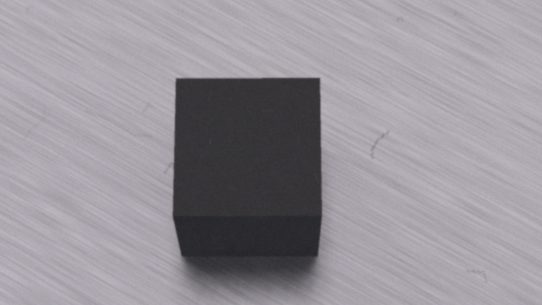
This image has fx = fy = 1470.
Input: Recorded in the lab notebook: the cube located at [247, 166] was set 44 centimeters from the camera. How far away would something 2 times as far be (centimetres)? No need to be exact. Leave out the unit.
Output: 88
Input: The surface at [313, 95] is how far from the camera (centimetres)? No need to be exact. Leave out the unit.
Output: 45
